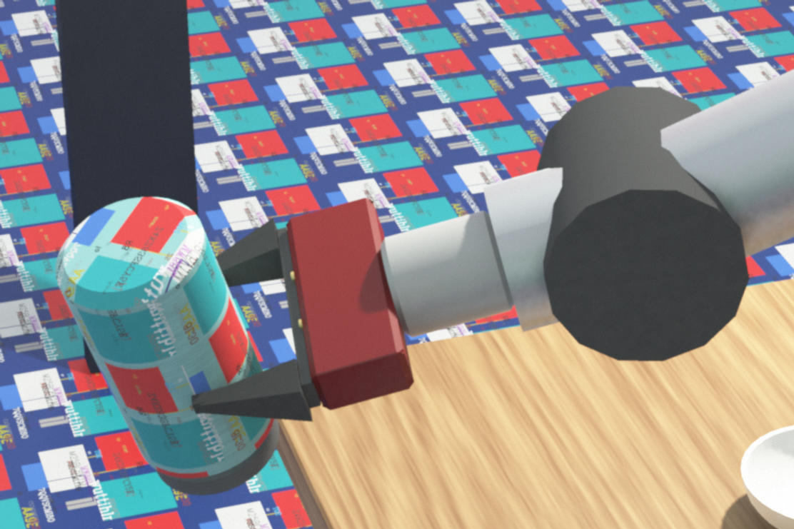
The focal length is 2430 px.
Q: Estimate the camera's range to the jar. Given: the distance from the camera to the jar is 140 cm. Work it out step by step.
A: Depth = 140.0 cm (given)
There's nothing to calculate: the depth is 140.0 cm.
